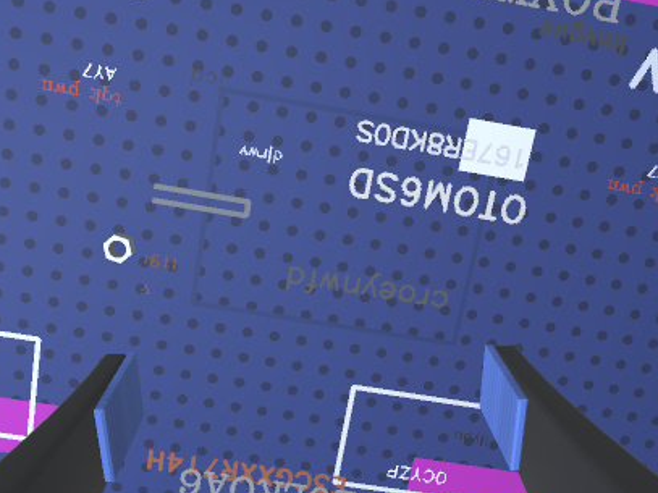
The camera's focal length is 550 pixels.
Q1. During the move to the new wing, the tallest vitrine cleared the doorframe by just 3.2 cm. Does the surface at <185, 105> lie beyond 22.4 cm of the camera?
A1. Yes

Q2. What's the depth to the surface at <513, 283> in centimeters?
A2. 29 cm

